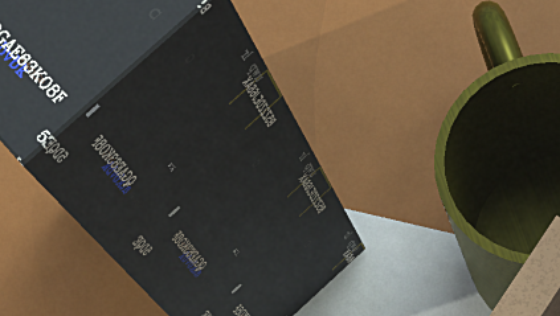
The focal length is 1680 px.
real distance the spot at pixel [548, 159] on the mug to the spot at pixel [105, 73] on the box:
21 cm.
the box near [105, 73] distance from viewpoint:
40 cm.
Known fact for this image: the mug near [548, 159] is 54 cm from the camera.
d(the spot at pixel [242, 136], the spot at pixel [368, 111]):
13 cm.
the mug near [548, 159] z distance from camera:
54 cm.
